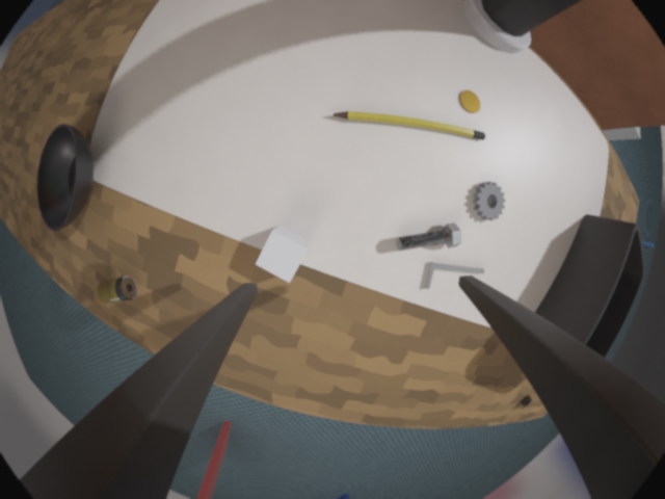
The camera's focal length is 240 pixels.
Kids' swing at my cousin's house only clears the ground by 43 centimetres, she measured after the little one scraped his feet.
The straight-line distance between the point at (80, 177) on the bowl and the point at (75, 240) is 11.9 centimetres.
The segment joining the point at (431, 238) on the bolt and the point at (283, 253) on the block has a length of 11.8 centimetres.
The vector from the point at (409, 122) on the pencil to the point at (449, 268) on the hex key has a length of 13.2 centimetres.
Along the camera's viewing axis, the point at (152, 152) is 17.2 centimetres out.
